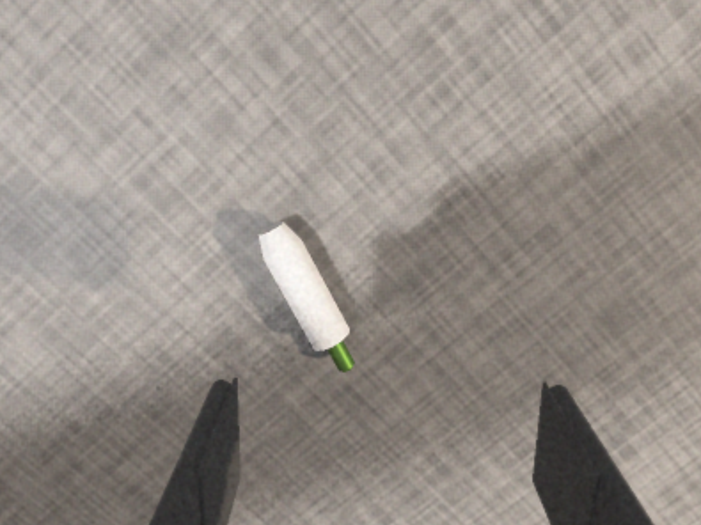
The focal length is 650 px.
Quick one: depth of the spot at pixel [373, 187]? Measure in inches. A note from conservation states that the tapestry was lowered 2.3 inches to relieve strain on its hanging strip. 7.4
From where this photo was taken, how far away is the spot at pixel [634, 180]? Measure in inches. 7.3
